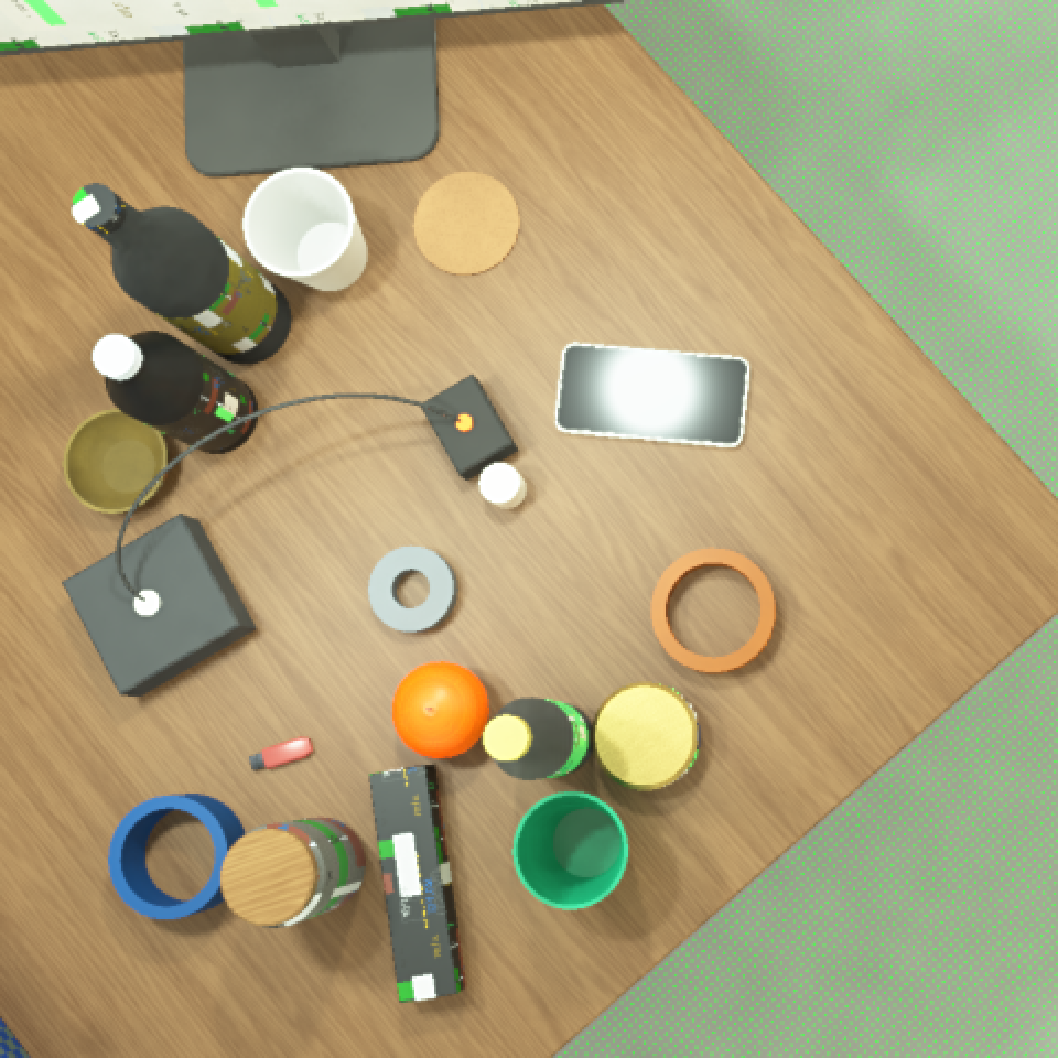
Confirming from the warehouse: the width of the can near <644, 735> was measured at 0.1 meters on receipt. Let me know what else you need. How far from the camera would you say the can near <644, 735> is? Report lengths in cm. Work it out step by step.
Physical size = 10.0 cm, as given
Edge pixels: (606, 774), (683, 697)
Size in pixels = √((683 − 606)² + (774 − 697)²) = 109 px
Focal length ≈ 1630 px
Distance from the camera = focal length × physical size / size in pixels = 1630 × 10.0 / 109 = 149.5 cm
